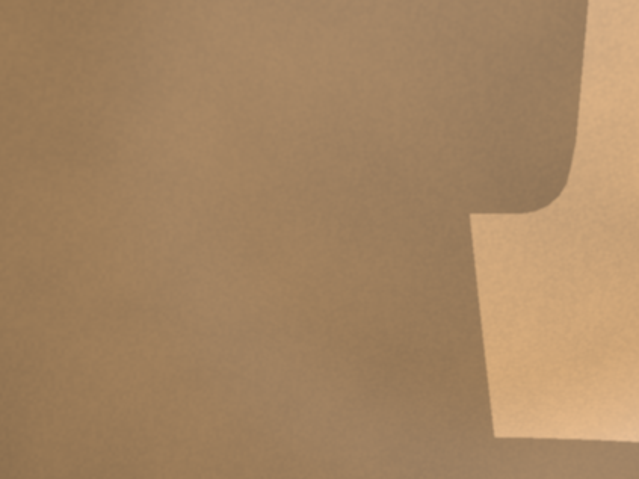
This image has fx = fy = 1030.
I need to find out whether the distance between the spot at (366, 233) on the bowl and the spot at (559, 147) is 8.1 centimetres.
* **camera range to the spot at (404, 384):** 15 centimetres
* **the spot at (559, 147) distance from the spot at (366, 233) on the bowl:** 2.8 centimetres
